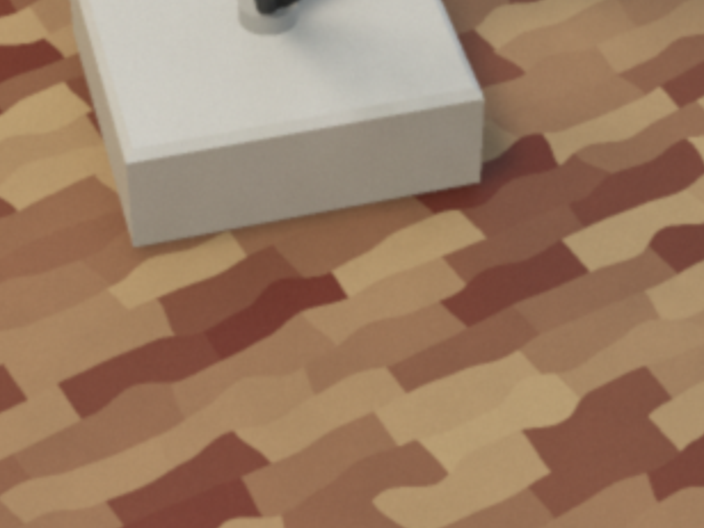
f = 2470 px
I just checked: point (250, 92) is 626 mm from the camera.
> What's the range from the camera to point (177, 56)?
Roughly 635 mm
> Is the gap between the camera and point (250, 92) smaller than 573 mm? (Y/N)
N
